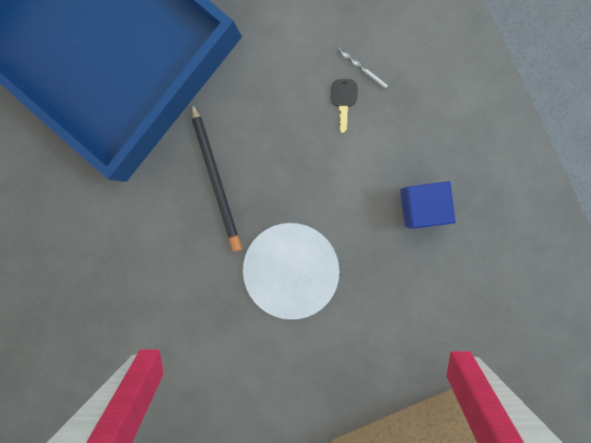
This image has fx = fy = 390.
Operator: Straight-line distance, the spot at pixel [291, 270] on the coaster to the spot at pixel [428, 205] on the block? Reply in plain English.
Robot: The vector from the spot at pixel [291, 270] on the coaster to the spot at pixel [428, 205] on the block has a length of 0.127 m.
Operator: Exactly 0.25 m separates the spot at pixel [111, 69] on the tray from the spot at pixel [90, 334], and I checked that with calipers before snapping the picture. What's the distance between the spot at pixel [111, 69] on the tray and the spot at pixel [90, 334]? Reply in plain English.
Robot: The vector from the spot at pixel [111, 69] on the tray to the spot at pixel [90, 334] has a length of 0.25 m.
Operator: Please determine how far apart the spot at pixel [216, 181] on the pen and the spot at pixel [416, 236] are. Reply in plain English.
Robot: The Euclidean distance from the spot at pixel [216, 181] on the pen to the spot at pixel [416, 236] measures 0.182 m.
